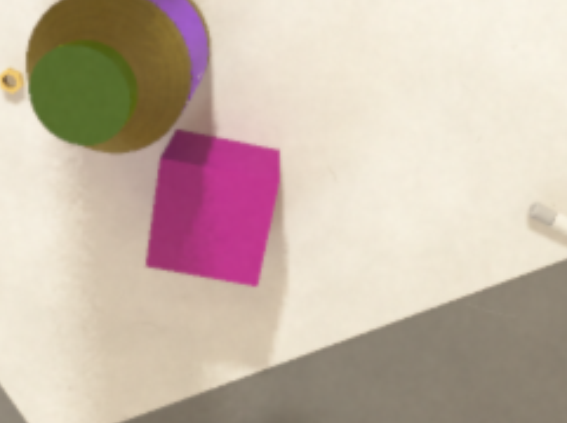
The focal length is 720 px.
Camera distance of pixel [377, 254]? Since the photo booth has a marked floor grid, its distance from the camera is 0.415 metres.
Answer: 0.415 metres
